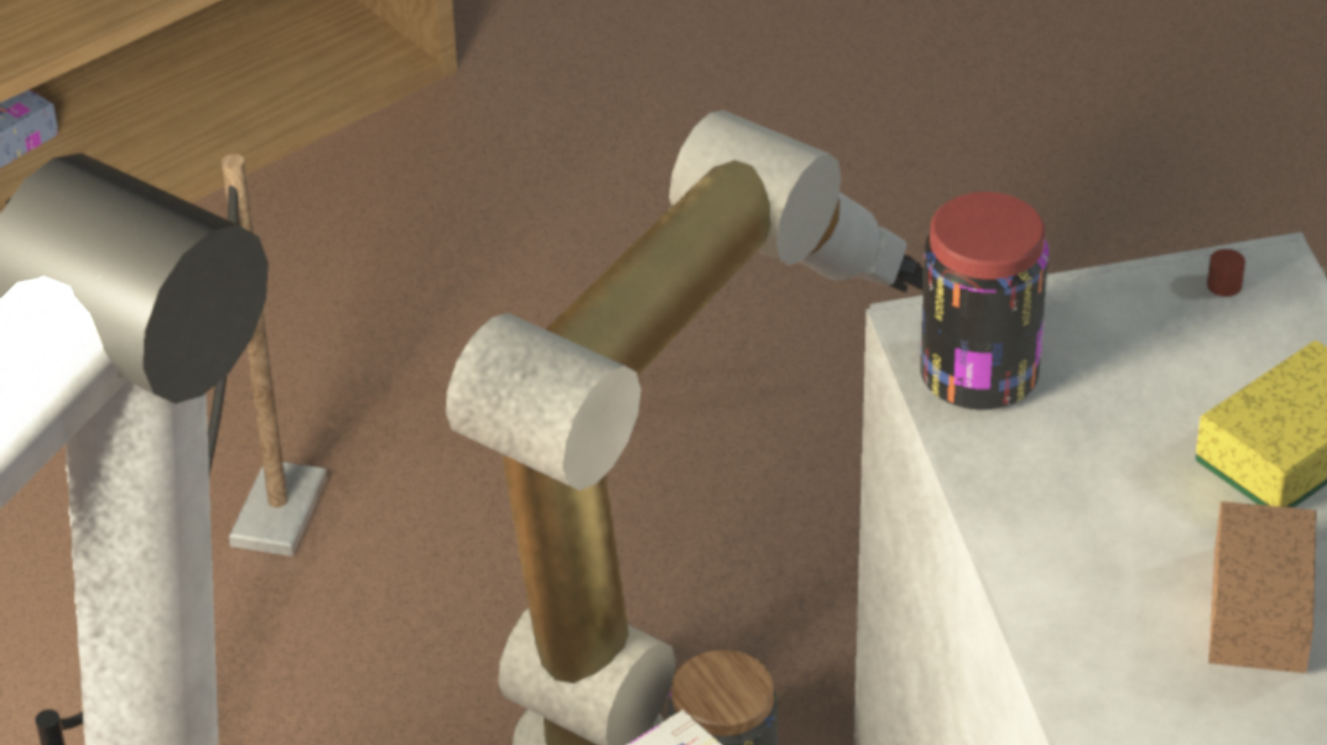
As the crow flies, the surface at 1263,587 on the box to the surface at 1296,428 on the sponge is 0.15 m.
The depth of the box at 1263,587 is 2.06 m.
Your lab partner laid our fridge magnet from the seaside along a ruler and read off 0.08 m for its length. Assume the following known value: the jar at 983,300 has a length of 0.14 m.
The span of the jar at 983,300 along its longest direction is 0.14 m.
